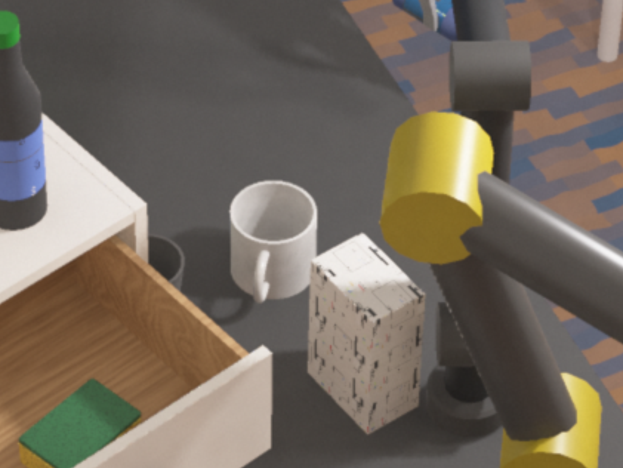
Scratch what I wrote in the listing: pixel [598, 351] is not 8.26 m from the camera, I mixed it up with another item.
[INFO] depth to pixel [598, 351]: 3.99 m.
